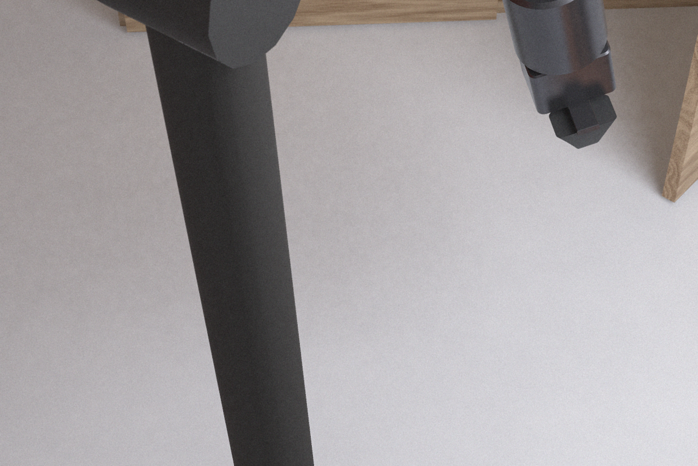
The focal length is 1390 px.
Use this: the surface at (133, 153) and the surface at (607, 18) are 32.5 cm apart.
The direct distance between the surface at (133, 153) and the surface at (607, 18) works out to 32.5 cm.
